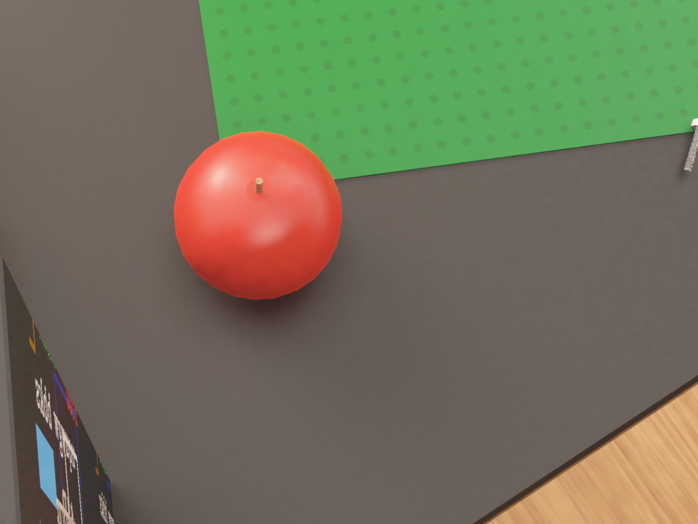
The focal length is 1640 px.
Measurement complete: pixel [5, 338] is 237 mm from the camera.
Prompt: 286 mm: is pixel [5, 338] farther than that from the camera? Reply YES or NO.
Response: NO

